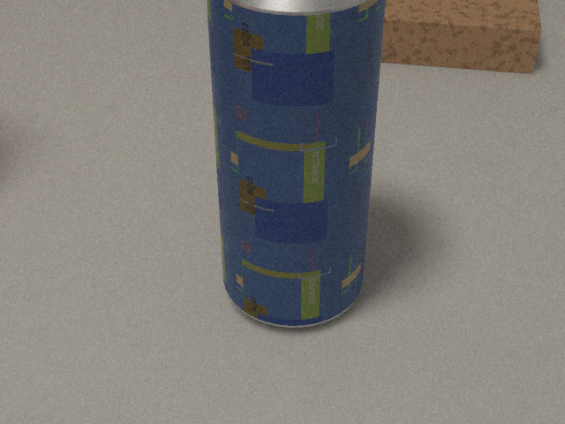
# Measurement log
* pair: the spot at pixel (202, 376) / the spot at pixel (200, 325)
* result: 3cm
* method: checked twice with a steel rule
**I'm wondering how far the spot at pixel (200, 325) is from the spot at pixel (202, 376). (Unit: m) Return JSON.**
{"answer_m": 0.03}

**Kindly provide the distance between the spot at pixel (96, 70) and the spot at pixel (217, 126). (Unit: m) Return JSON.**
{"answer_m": 0.245}

